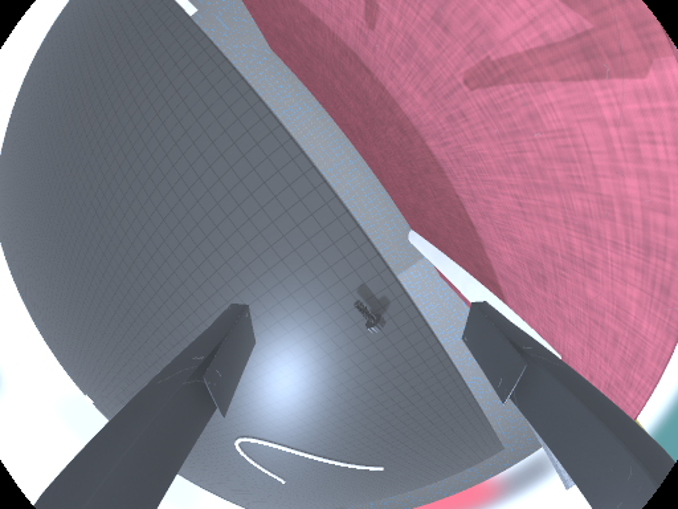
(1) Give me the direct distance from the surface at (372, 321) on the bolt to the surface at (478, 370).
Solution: About 1722 millimetres.
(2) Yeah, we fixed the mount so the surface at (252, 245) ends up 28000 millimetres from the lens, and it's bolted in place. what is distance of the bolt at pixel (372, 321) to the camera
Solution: About 226 millimetres.
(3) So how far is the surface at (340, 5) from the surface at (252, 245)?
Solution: About 312 millimetres.
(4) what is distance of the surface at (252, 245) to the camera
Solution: It looks closer to 219 millimetres, so I'd double-check that 28000 millimetres.
